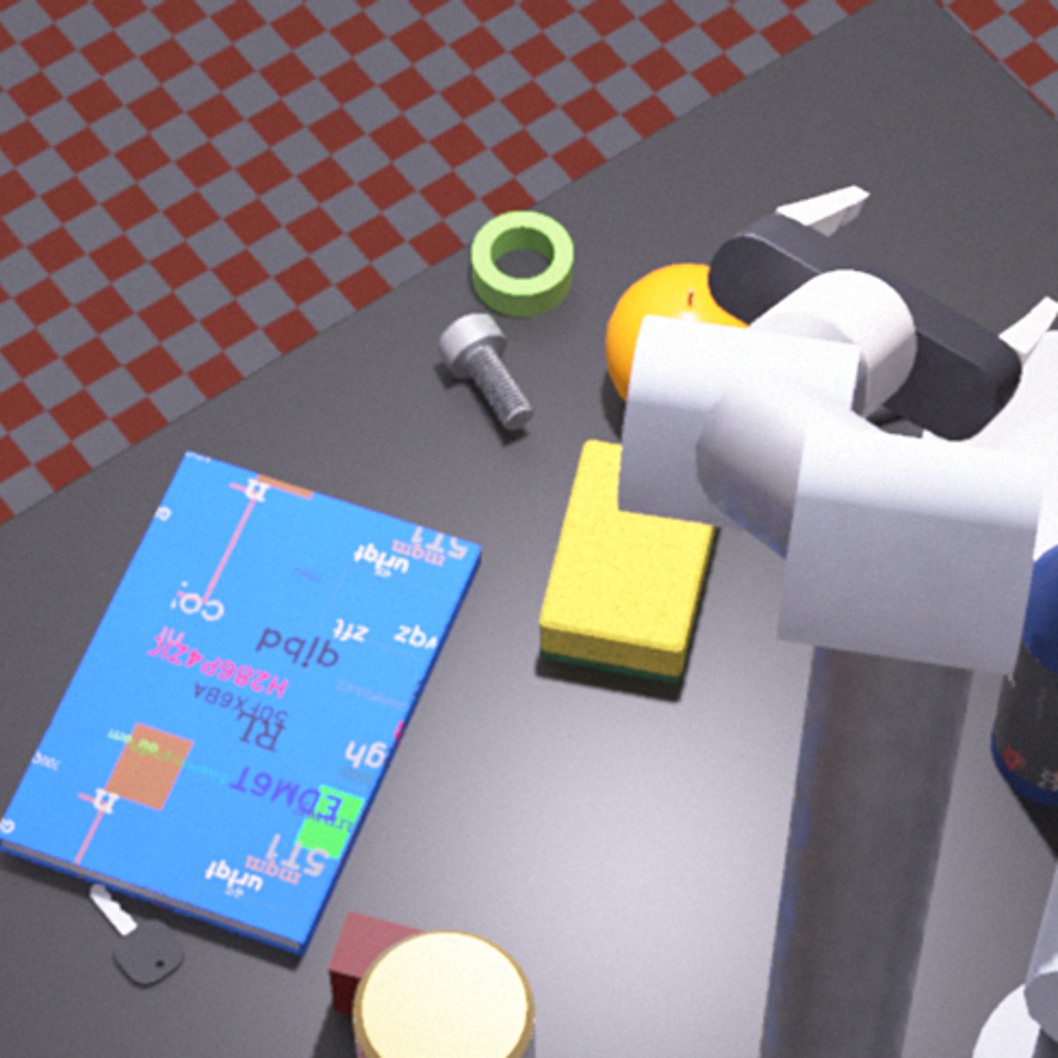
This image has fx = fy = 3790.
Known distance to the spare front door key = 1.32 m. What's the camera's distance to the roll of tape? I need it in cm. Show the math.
Real size ~ 4.7 cm
Endpoints: (473, 264), (571, 264)
Apparent size = 571 - 473 = 98 px
Distance = focal length * real size / apparent size = 3790 * 4.7 / 98 = 181.8 cm
